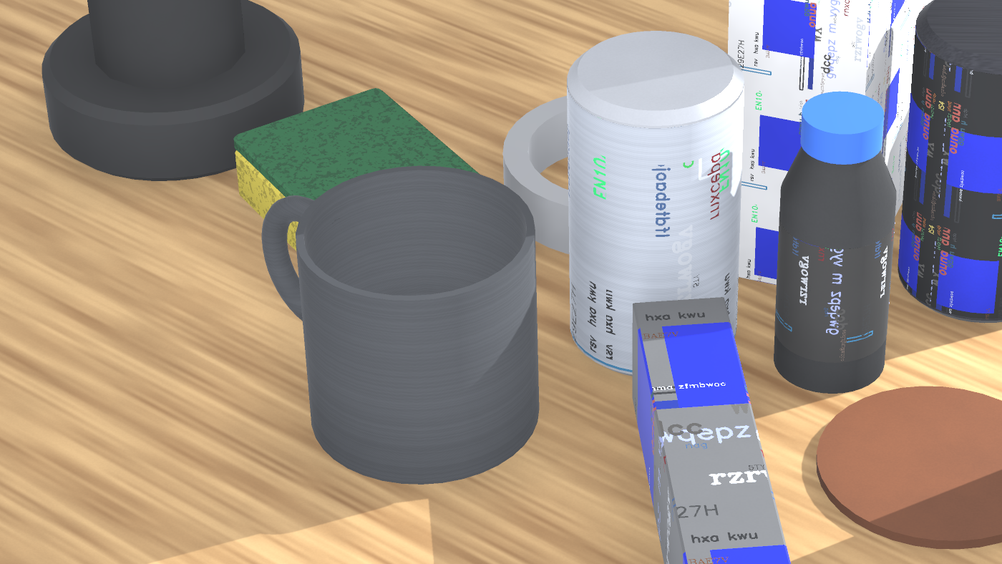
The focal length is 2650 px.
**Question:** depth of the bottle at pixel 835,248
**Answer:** Approximately 98.2 cm.

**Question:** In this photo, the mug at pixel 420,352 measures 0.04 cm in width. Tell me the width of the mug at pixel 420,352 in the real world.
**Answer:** That 0.04 cm doesn't fit this picture. I'd estimate 8.9 cm.

